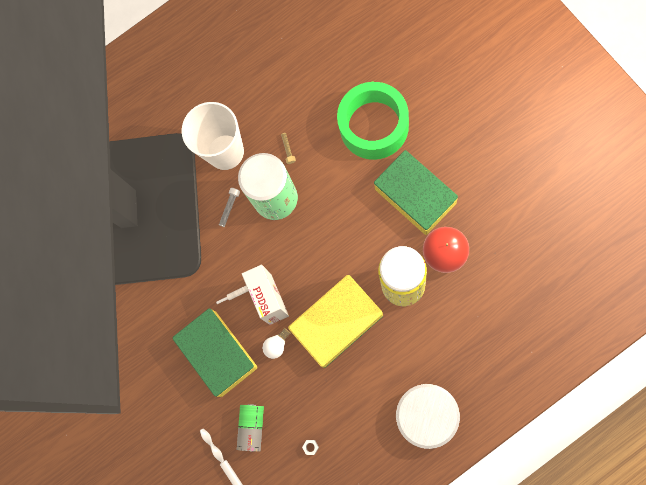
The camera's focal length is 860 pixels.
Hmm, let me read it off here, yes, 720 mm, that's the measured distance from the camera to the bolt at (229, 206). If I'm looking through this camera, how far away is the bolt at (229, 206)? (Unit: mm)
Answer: Depth: 720 mm.
